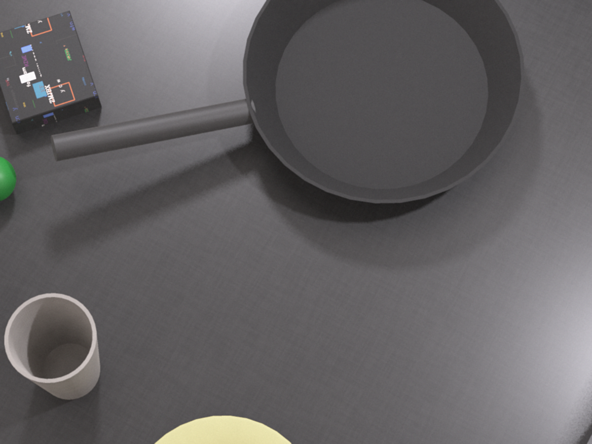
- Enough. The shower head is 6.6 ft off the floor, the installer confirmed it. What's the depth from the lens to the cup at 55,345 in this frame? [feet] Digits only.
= 4.5
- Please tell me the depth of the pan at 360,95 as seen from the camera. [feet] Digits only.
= 4.8
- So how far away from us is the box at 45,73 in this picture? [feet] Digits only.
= 4.7
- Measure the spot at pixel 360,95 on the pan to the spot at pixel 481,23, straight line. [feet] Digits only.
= 0.4
